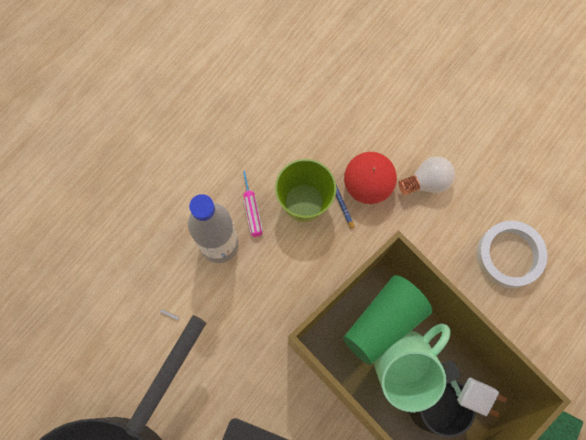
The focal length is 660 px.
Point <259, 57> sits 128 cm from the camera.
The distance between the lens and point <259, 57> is 128 cm.
